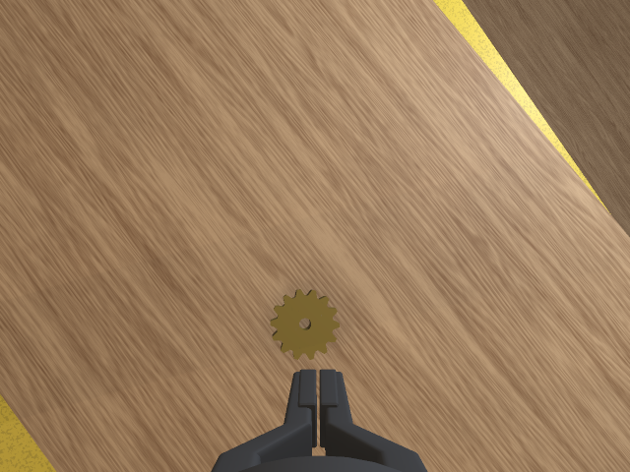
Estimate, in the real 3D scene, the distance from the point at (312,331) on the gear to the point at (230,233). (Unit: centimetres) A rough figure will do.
Around 8 cm

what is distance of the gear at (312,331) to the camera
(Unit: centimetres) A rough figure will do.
Around 23 cm

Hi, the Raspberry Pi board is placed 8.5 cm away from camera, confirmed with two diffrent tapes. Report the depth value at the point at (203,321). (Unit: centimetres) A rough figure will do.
Around 24 cm

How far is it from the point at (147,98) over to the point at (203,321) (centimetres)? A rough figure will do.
Around 15 cm

